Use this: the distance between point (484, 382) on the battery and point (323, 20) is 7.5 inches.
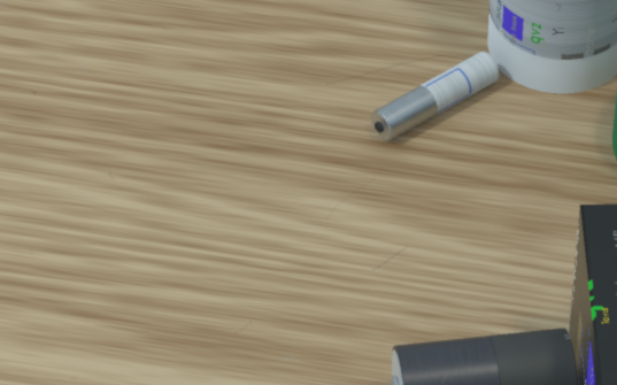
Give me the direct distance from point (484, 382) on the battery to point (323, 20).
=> 7.5 inches
